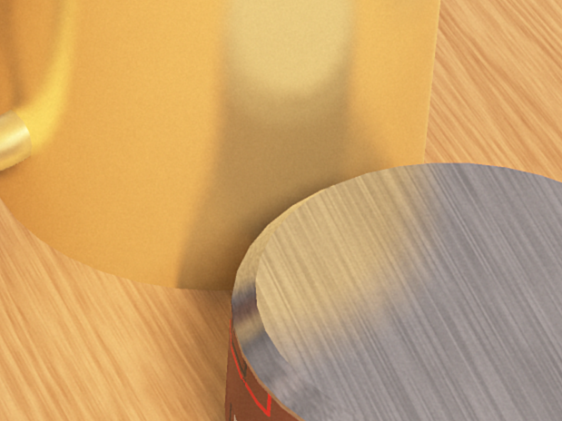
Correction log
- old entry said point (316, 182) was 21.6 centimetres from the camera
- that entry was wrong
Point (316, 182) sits 63.4 centimetres from the camera.
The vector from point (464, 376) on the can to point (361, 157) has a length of 7.5 centimetres.
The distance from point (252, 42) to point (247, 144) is 2.4 centimetres.
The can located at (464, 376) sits 57.5 centimetres from the camera.
